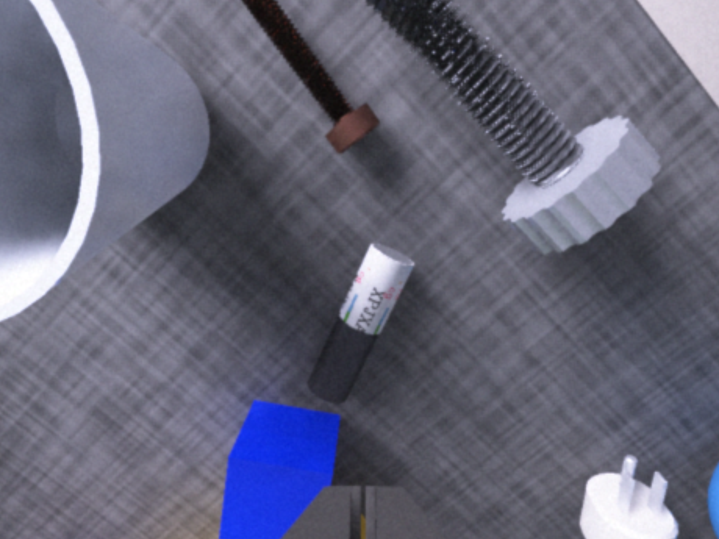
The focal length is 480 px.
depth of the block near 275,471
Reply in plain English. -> Its depth is about 179 mm.
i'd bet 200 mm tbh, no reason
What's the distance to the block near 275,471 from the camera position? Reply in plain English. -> Depth: 179 mm.
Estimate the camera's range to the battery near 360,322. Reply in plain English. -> 183 mm, roughly.
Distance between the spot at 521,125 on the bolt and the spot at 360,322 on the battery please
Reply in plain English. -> Straight line: 89 mm.
